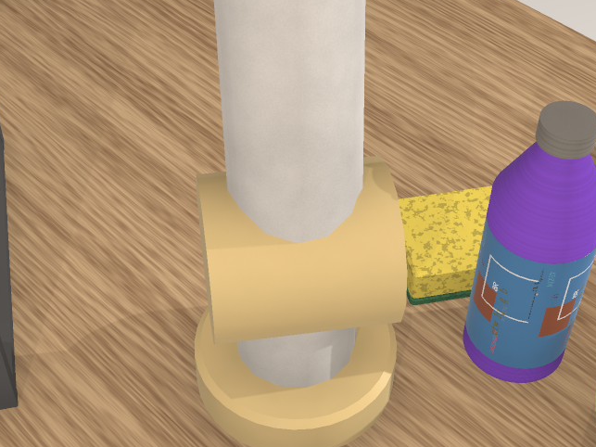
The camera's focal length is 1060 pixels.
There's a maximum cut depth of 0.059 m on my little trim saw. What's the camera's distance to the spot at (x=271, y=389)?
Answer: 0.596 m
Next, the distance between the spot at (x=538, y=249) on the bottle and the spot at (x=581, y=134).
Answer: 0.067 m
